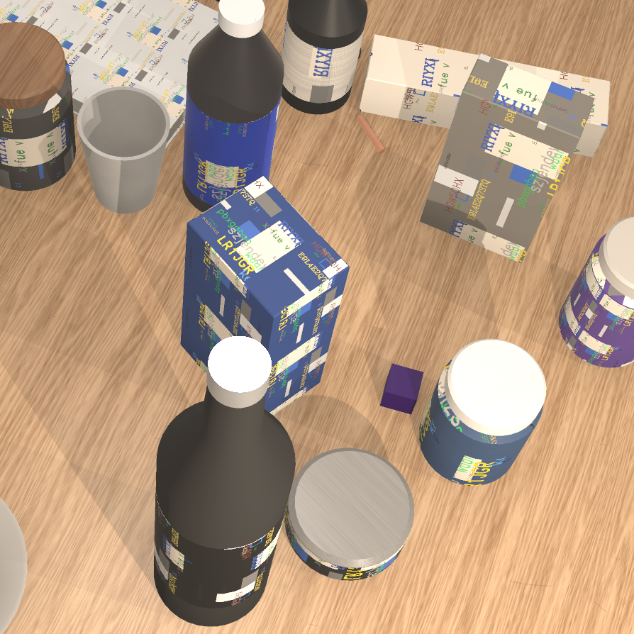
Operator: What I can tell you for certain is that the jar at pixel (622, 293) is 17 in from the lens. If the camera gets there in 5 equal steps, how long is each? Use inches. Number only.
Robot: 3.4
